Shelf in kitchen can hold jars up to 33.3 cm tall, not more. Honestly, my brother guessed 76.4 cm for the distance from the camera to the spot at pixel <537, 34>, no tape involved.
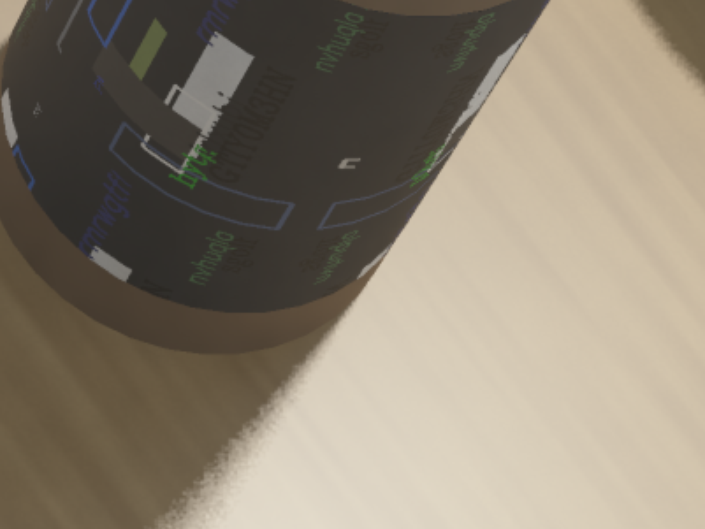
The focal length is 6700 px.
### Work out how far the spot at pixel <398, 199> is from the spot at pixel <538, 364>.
about 5.9 cm

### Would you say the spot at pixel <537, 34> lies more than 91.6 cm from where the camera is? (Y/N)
Y

